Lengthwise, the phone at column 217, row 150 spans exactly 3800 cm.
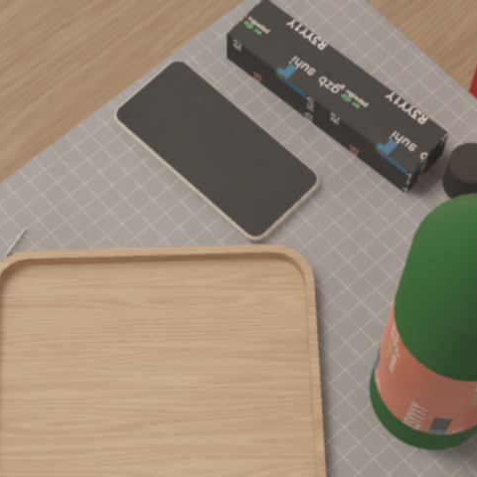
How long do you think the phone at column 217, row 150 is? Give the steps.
3800 cm can't be right, so I'll go by the picture.
Depth ~ 102.5 cm
Edge pixels: (144, 85), (291, 214)
Size in pixels = sqrt((291 - 144)**2 + (214 - 85)**2) = 196 px
Focal length ~ 1320 px
Actual size = depth * size in pixels / focal length = 102.5 * 196 / 1320 = 15.2 cm
